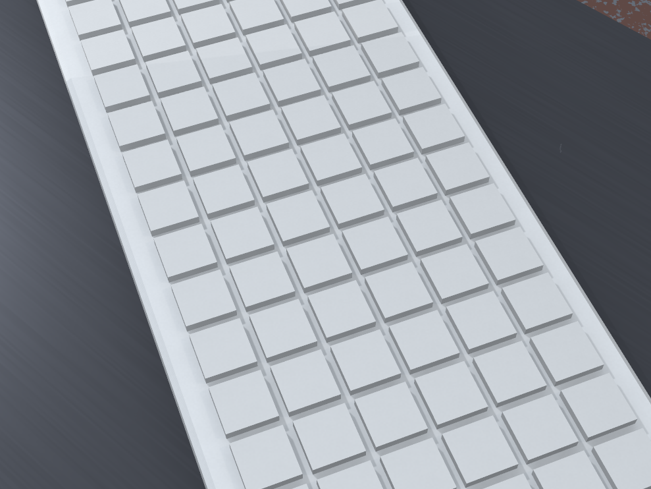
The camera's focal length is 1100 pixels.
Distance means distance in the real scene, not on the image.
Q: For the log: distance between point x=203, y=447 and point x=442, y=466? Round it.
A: ~7 cm
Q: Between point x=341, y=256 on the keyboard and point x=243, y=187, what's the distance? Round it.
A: ~4 cm
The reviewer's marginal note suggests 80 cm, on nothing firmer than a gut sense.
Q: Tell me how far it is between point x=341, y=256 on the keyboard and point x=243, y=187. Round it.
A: ~4 cm
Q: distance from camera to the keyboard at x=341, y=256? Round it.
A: ~35 cm
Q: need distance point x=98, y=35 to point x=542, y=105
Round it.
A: ~17 cm
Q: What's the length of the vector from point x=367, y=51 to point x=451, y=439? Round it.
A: ~15 cm
